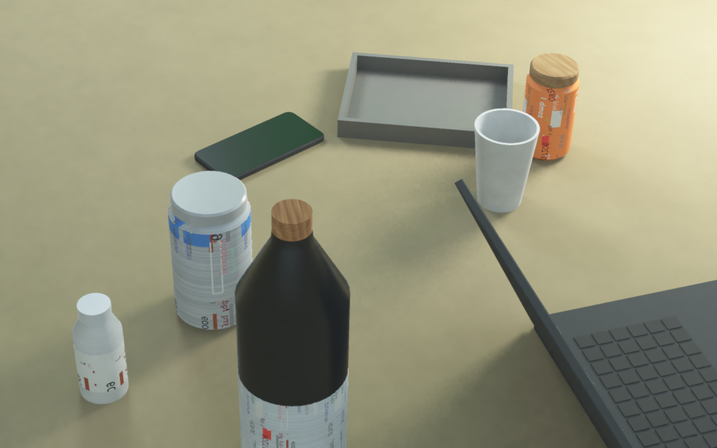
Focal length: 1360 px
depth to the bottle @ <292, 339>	1002 mm
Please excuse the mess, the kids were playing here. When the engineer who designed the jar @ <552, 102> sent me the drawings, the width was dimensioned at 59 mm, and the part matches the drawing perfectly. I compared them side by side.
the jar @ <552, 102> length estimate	124 mm
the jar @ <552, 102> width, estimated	59 mm
